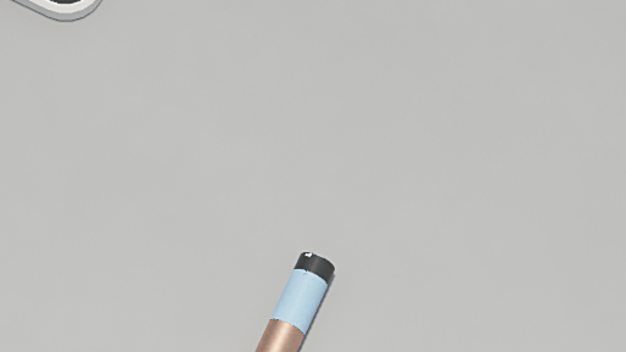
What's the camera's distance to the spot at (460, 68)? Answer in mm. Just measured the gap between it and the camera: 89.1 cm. 891 mm
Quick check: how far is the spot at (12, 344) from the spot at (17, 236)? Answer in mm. 24 mm
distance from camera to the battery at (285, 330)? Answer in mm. 860 mm
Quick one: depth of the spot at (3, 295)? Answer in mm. 870 mm
